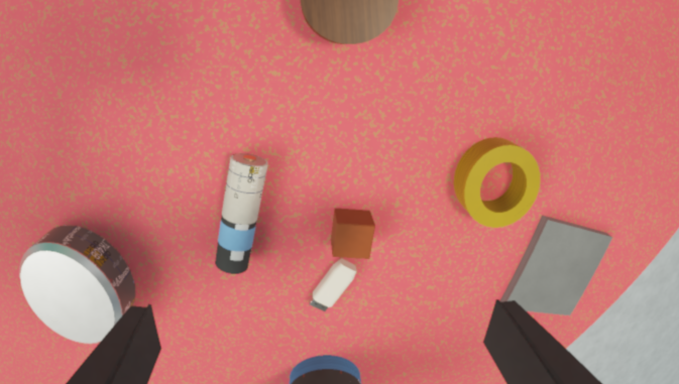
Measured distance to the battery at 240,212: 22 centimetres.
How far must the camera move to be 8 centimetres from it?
14 centimetres
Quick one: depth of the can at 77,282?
21.4 centimetres
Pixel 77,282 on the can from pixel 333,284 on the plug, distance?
17.2 centimetres
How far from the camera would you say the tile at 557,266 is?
27 centimetres
